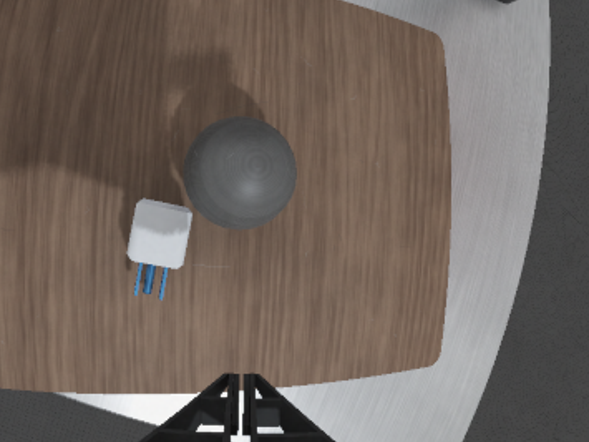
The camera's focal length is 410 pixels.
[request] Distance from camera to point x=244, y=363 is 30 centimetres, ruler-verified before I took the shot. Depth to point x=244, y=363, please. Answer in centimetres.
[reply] The stated value is 30 cm.
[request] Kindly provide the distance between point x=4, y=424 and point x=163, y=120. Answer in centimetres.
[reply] I get 129 cm.
